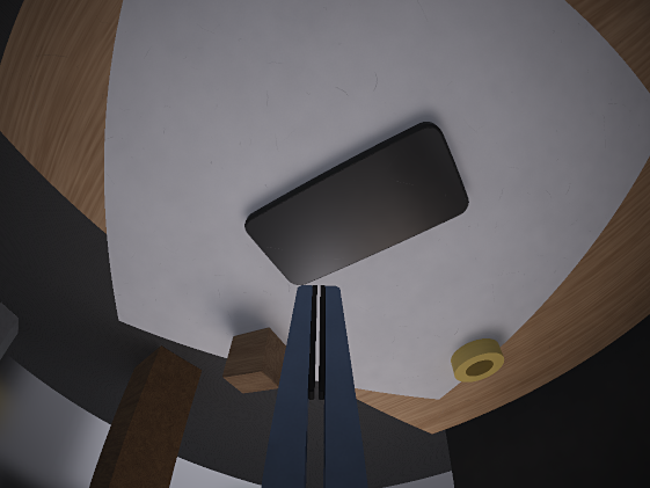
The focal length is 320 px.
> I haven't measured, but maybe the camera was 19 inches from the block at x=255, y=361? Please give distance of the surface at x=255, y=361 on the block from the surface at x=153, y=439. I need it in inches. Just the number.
65.8
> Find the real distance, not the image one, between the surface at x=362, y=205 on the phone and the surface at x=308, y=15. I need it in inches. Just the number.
4.7
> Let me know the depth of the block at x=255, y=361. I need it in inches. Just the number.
10.3
